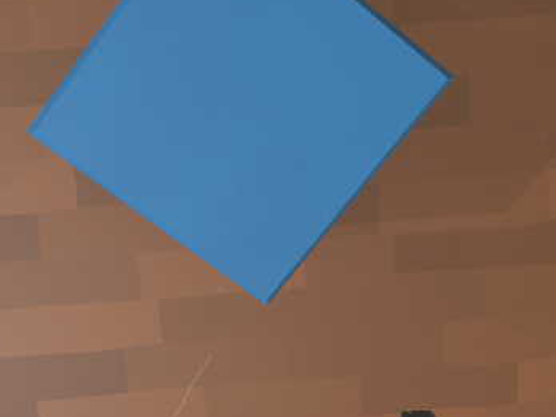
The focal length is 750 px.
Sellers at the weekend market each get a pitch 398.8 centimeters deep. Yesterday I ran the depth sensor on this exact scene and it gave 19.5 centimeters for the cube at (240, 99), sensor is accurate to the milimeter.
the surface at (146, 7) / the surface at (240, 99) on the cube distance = 3.3 centimeters
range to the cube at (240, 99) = 19.5 centimeters
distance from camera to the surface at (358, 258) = 29.3 centimeters
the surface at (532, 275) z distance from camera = 30 centimeters
